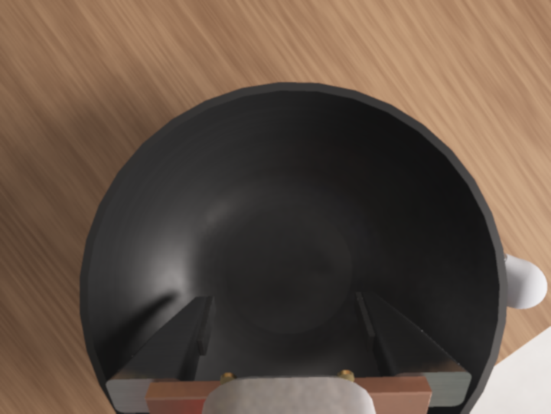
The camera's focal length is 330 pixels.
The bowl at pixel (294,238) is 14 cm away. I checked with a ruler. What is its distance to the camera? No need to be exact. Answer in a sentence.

The depth of the bowl at pixel (294,238) is 14 cm.

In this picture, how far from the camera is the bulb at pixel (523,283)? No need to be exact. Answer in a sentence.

The camera sees the bulb at pixel (523,283) at a depth of 13 cm.

